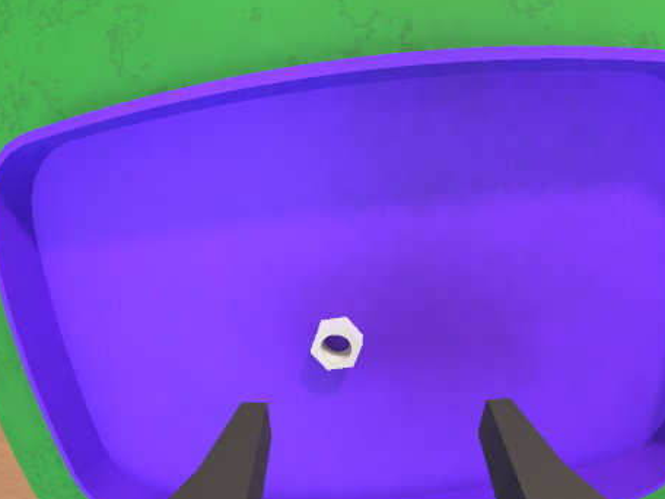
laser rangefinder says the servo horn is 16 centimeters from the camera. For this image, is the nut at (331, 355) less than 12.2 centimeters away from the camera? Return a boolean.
false
